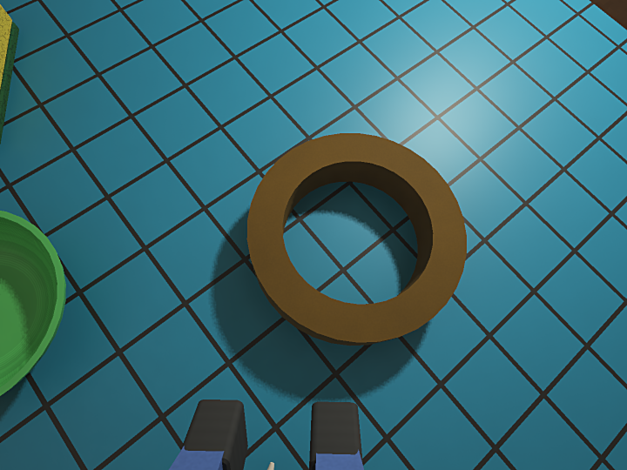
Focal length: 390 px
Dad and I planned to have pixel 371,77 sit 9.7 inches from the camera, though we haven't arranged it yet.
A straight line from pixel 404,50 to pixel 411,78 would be 0.9 inches long.
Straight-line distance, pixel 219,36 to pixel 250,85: 1.7 inches.
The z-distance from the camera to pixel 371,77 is 10.2 inches.
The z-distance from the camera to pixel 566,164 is 9.7 inches.
